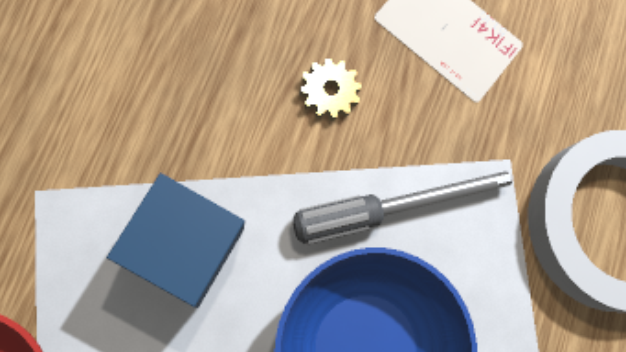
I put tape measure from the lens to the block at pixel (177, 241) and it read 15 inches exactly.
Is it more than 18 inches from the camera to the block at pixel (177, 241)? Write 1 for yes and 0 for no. 0
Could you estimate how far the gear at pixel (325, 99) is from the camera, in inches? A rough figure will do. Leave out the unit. 18
